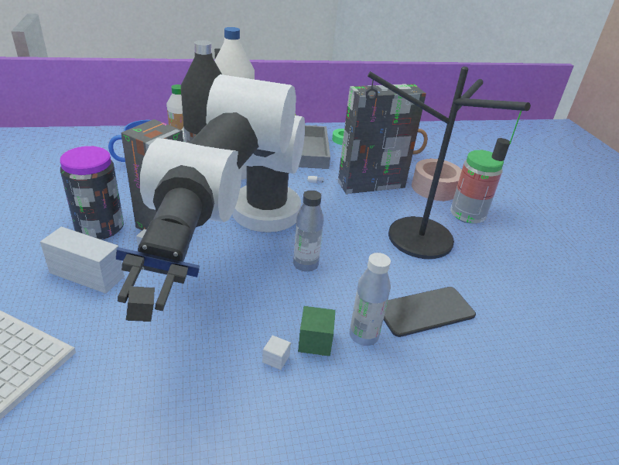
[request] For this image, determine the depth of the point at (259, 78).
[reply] Around 138 centimetres.
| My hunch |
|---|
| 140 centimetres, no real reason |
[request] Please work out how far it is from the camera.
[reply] I'd say 138 centimetres.
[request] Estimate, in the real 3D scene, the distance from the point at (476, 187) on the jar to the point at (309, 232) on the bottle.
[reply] Somewhere around 37.8 centimetres.
